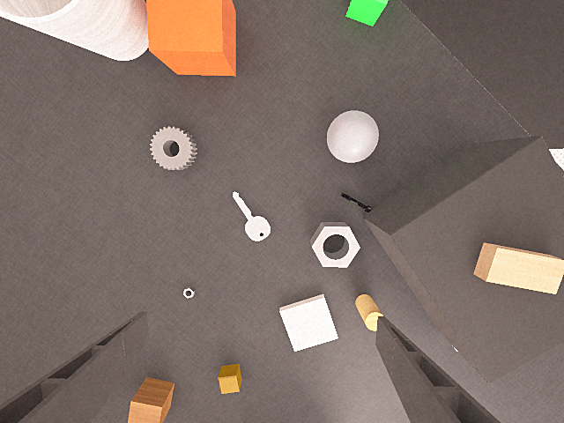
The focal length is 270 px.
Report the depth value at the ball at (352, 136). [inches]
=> Its depth is about 8.4 inches.
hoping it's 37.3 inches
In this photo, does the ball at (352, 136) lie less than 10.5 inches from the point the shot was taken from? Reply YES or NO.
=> YES.
